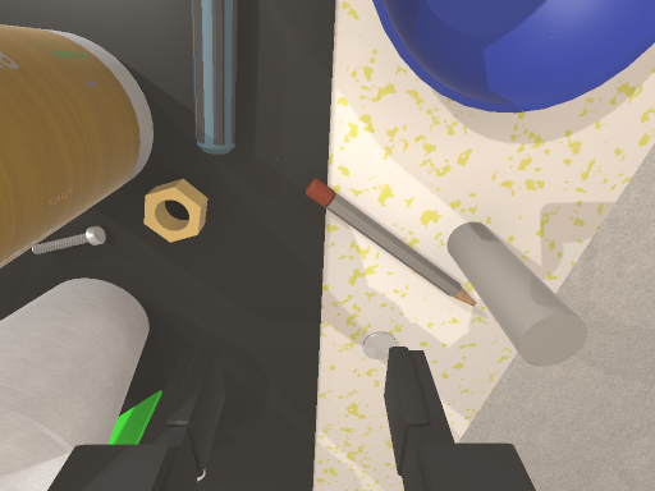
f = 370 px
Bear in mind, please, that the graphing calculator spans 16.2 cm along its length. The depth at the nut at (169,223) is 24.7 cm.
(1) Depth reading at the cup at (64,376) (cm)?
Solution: 19.6 cm
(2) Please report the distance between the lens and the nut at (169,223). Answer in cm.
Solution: 24.7 cm
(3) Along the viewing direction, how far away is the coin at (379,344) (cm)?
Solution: 31.4 cm
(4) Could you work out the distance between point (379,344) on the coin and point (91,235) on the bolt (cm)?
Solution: 23 cm
